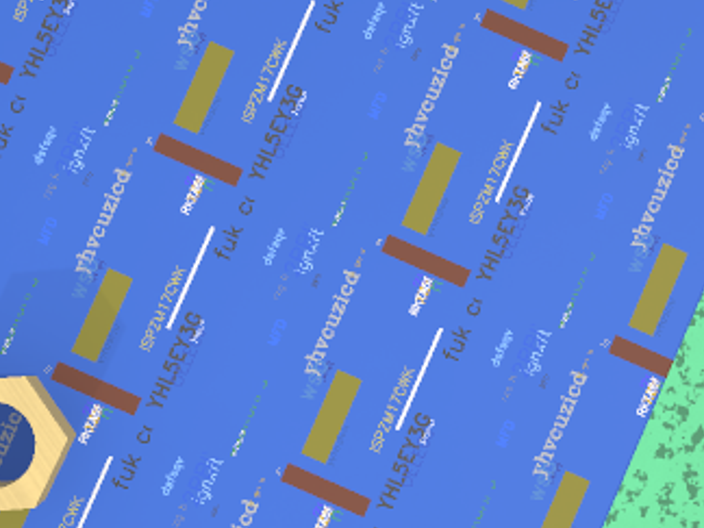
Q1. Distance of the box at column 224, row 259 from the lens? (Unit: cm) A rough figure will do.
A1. roughly 22 centimetres

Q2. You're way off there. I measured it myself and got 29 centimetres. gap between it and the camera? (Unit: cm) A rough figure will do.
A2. 29 centimetres

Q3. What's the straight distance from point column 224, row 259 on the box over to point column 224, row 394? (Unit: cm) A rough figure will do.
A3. roughly 4 centimetres

